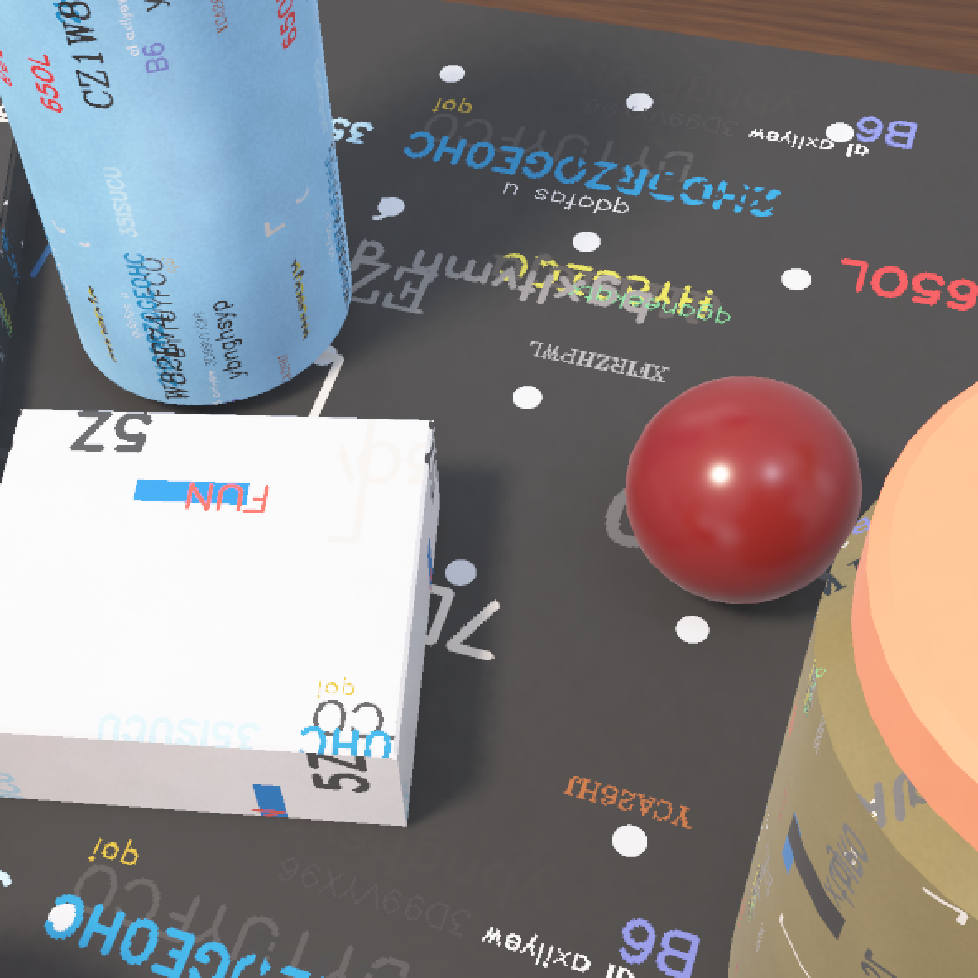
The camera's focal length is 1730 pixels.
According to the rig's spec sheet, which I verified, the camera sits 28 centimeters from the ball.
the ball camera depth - 28 centimeters
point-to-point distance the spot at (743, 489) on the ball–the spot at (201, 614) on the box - 9 centimeters
